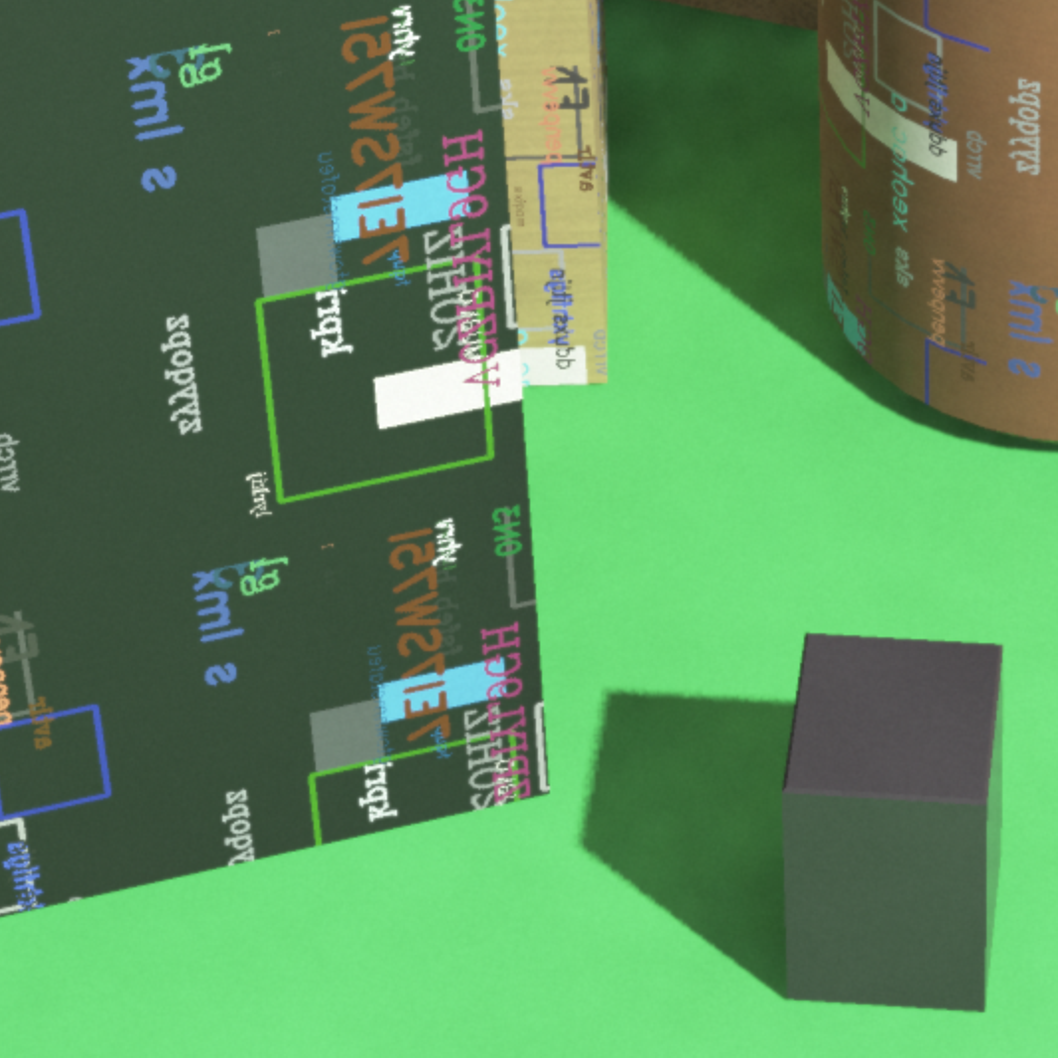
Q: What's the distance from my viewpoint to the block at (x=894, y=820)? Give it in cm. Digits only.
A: 61.1
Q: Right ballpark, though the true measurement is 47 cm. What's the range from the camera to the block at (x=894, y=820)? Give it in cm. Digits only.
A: 47
